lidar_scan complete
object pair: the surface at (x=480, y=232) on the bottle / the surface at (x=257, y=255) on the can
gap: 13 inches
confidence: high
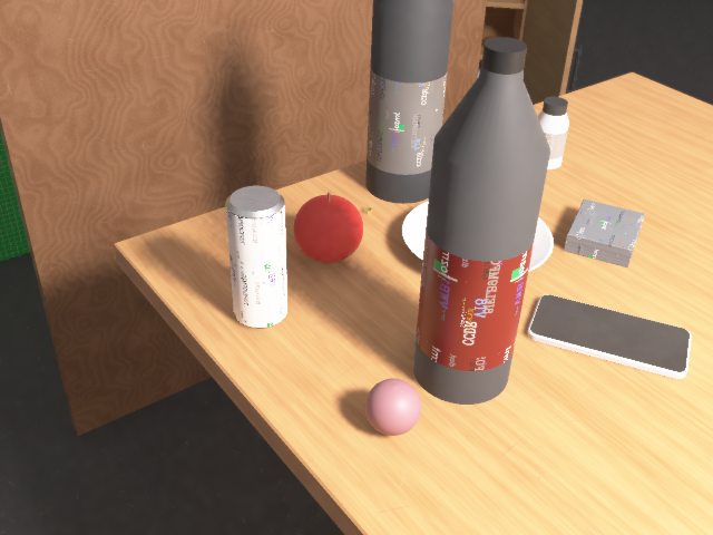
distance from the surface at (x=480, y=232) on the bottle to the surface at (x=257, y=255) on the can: 13 inches
